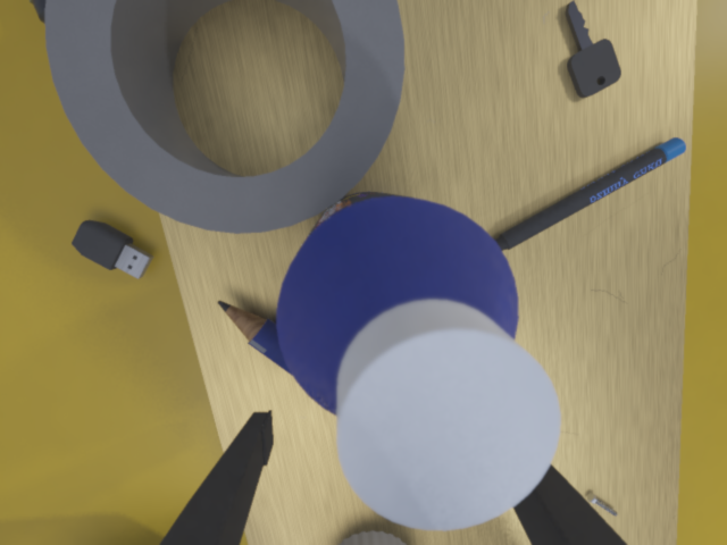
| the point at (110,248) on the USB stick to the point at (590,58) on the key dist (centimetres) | 23 |
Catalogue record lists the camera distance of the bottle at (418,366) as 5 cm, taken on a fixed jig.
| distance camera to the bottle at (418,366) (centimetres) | 5 |
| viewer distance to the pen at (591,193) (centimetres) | 19 |
